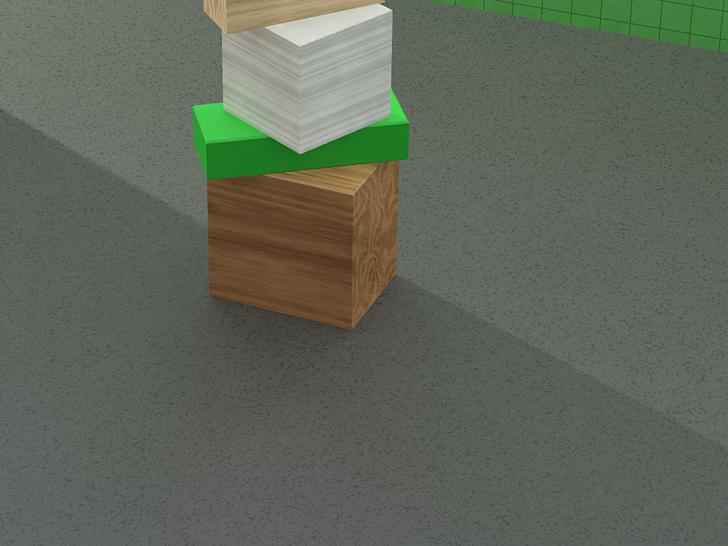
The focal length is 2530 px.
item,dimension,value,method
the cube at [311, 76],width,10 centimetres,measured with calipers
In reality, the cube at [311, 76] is 10 centimetres wide.
